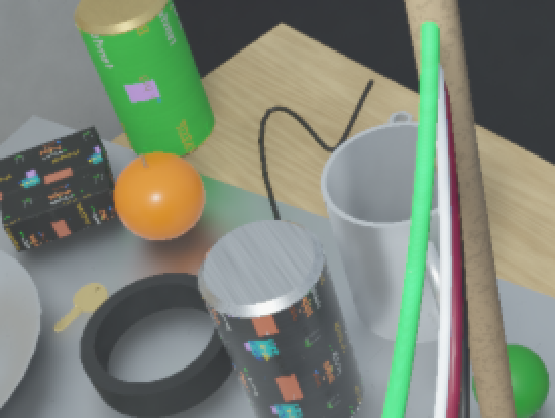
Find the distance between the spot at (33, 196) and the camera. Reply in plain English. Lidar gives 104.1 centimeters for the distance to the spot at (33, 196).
The spot at (33, 196) sits 104.1 centimeters from the camera.
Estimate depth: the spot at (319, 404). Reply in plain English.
Measured from the camera, the spot at (319, 404) is 78.9 centimeters away.
